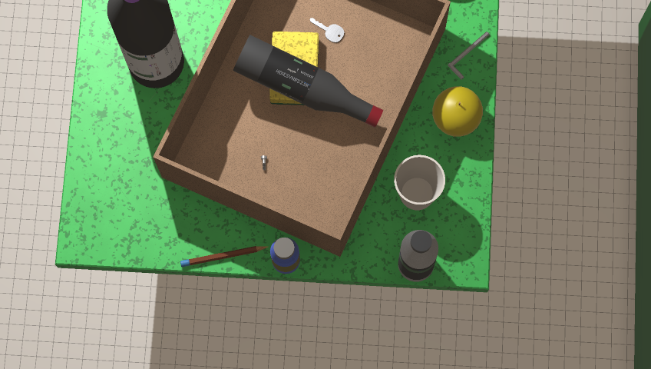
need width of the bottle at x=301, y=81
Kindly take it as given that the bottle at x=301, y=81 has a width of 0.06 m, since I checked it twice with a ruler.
0.06 m.

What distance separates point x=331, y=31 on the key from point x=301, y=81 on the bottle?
0.15 m.

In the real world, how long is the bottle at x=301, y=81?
0.23 m.

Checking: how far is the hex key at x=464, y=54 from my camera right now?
2.49 m.

